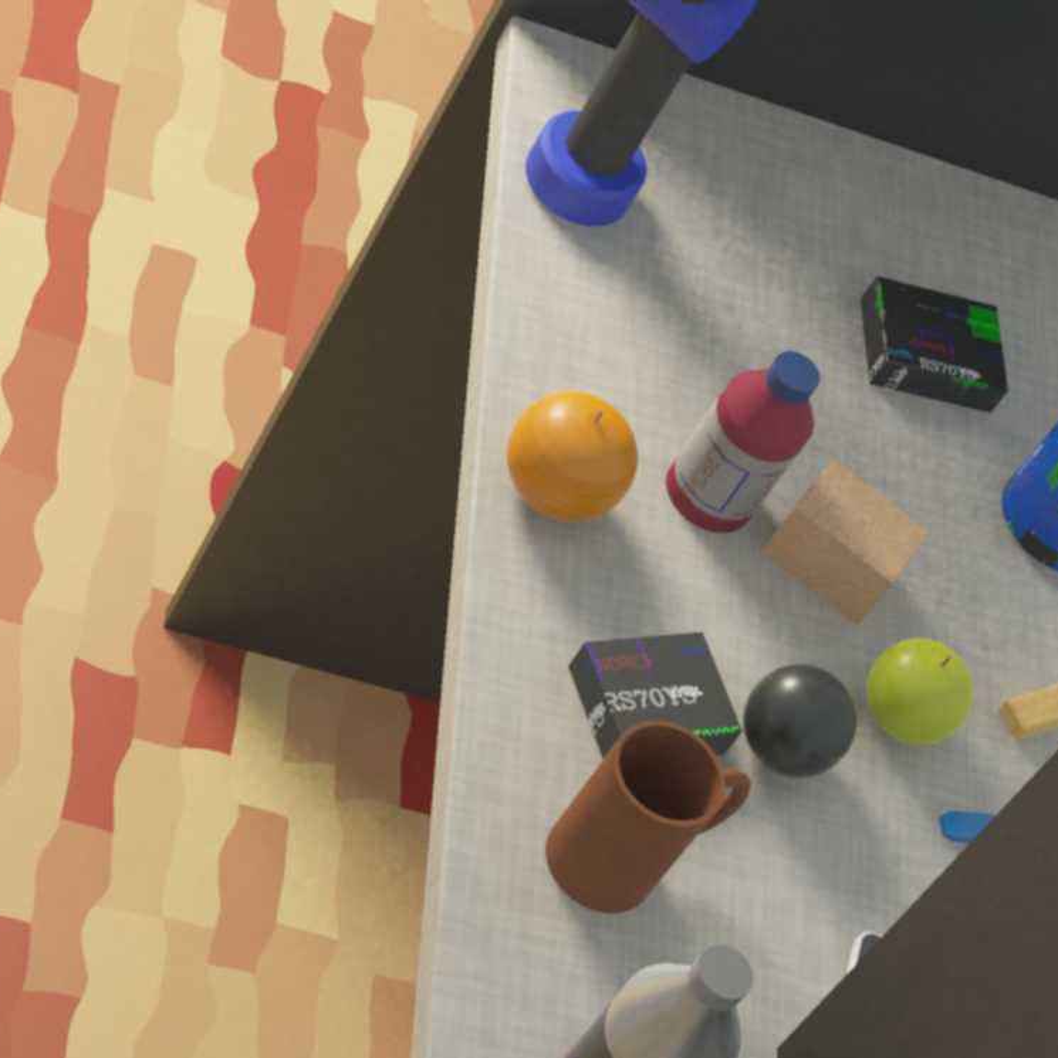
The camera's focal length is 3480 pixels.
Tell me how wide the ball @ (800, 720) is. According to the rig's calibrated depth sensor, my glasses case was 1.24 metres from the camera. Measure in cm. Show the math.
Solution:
Distance from the camera ≈ 201.3 cm
Edges: (743, 720), (855, 720)
Apparent span = 855 - 743 = 112 px
Actual span = distance from the camera · apparent span / focal length = 201.3 · 112 / 3480 = 6.5 cm
